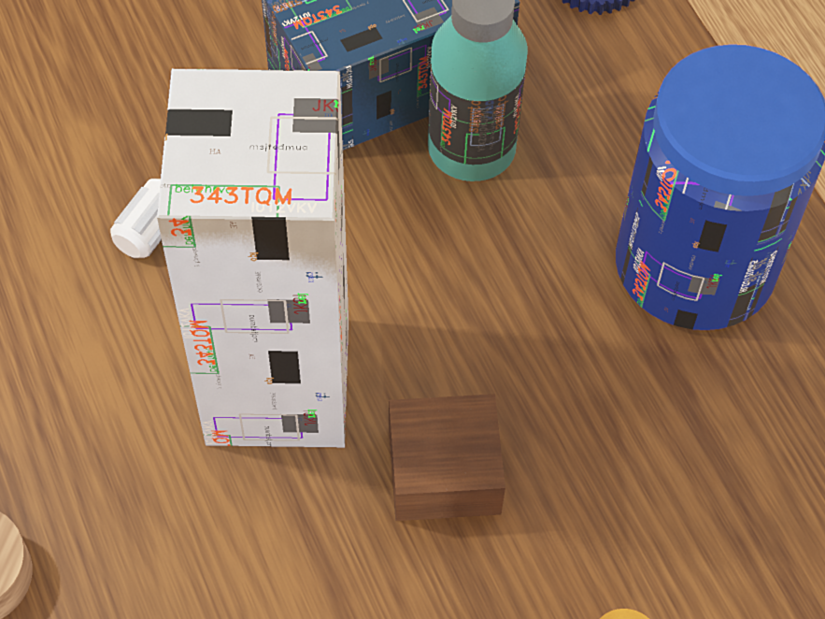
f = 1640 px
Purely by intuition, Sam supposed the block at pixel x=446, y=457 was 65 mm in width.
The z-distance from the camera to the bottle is 811 mm.
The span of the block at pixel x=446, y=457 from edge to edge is 52 mm.
